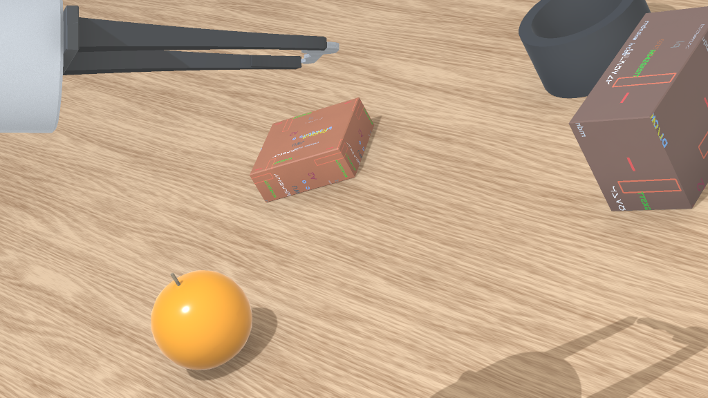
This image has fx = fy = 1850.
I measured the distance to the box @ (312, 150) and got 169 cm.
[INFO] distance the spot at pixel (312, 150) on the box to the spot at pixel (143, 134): 35 cm
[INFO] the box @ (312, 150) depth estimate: 169 cm
